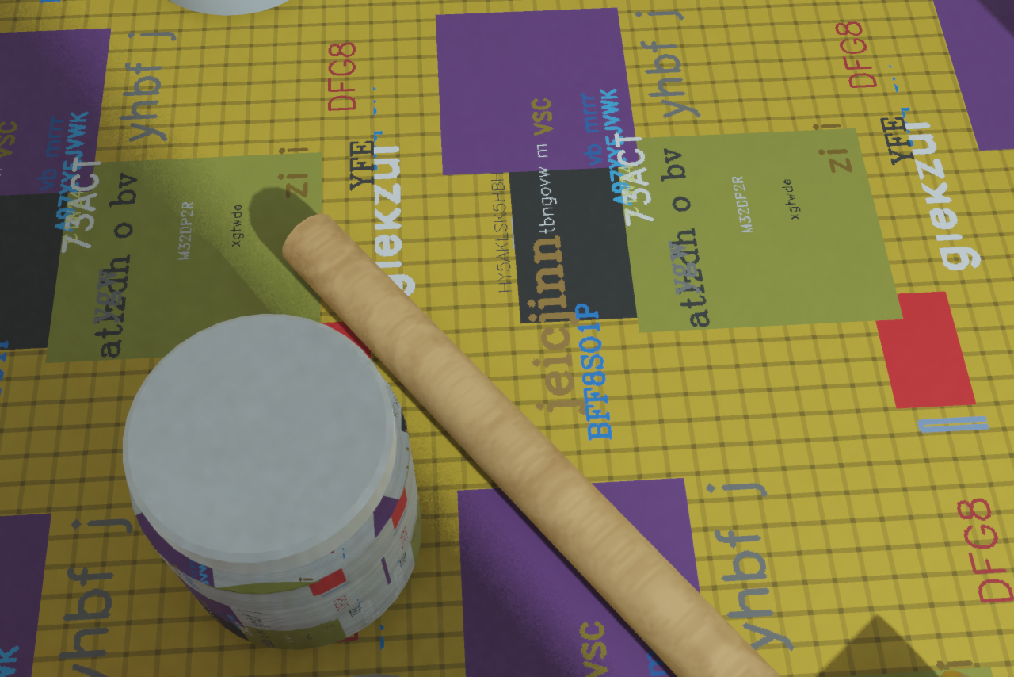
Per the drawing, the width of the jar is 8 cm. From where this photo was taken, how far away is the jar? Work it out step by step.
True span = 8.0 cm (from the question)
Edges: (132, 506), (412, 460)
Span in the image = sqrt((412 - 132)^2 + (506 - 460)^2) = 284 px
Focal length ≈ 1170 px
Depth = focal length * true span / span in the image = 1170 * 8.0 / 284 = 33.0 cm
